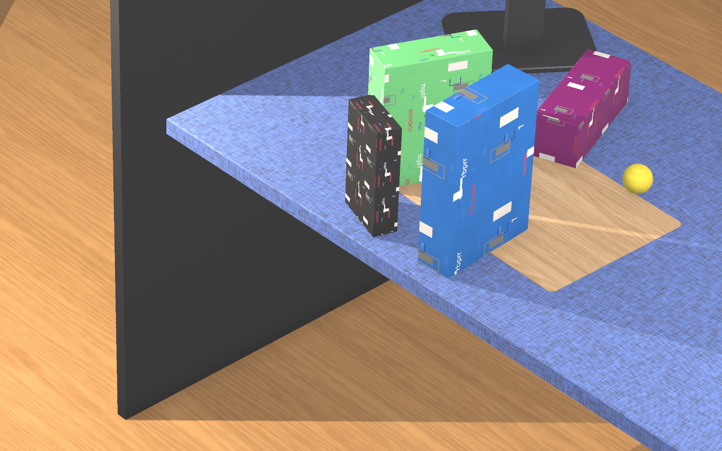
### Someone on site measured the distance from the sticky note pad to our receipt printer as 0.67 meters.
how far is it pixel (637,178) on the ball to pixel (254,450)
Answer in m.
about 0.85 meters

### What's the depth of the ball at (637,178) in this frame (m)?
about 4.19 meters

